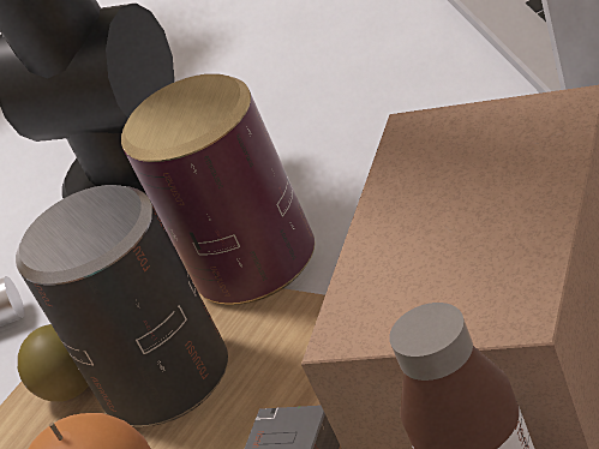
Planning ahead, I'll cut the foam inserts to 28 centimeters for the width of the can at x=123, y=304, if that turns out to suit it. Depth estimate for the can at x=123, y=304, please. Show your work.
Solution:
Real size ≈ 7.2 cm
Opposite edges: (61, 339), (187, 273)
Size in pixels = √((187 − 61)² + (339 − 273)²) = 142 px
Focal length ≈ 1560 px
Depth = focal length × real size / size in pixels = 1560 × 7.2 / 142 = 79.1 cm
